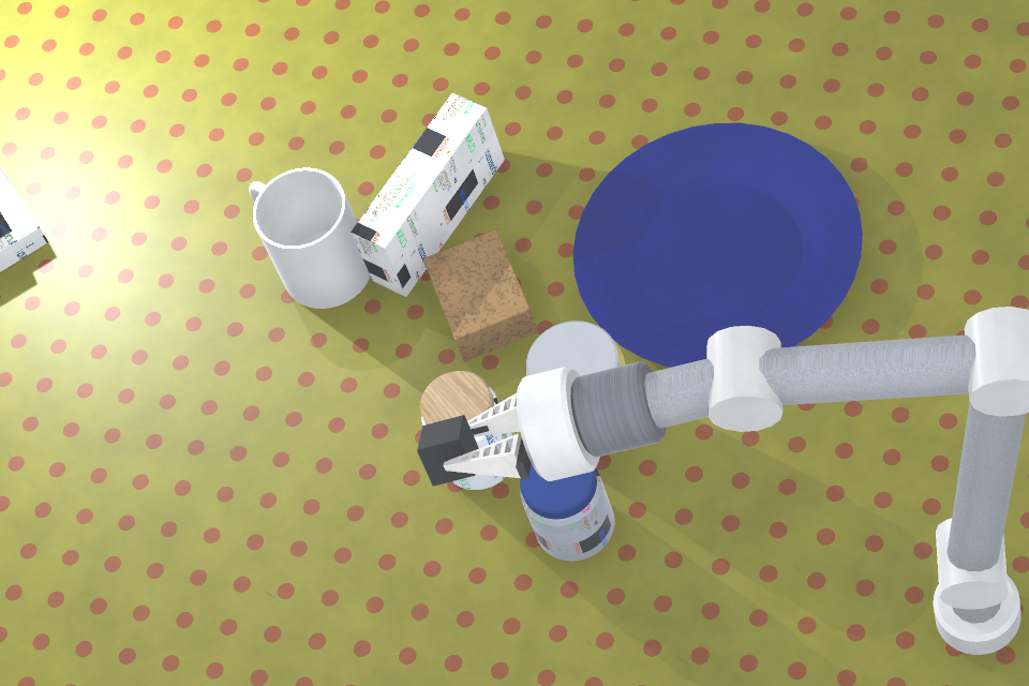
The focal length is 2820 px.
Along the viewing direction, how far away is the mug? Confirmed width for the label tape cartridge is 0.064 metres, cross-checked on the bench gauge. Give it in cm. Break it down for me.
Real span ≈ 13.6 cm
Endpoints: (283, 173), (341, 304)
Span in the image = √((341 - 283)² + (304 - 173)²) = 143 px
Distance from the camera = focal length · real span / span in the image = 2820 · 13.6 / 143 = 268.2 cm
